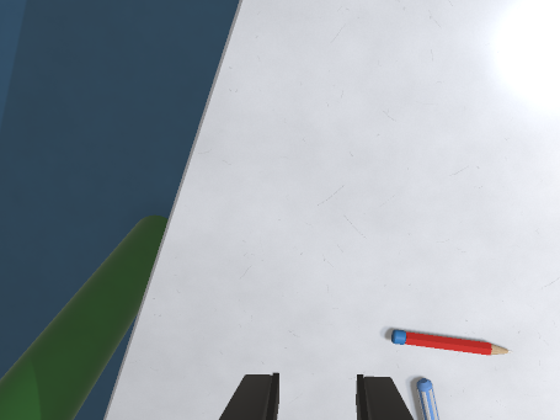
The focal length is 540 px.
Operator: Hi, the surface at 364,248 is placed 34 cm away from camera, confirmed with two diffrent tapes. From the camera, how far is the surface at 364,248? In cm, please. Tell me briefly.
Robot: The depth at the surface at 364,248 is 34 centimeters.
